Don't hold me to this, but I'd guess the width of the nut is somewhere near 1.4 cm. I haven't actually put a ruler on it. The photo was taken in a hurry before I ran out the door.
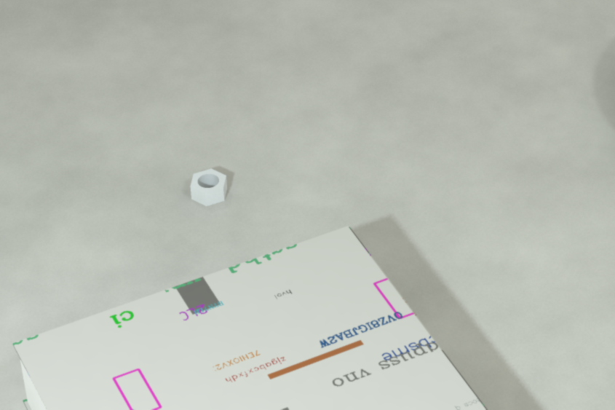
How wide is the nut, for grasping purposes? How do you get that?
Depth ≈ 96.9 cm
Opposite edges: (191, 187), (226, 187)
Size in pixels = 226 − 191 = 35 px
Focal length ≈ 2020 px
Physical size = depth × size in pixels ÷ focal length = 96.9 × 35 ÷ 2020 = 1.7 cm
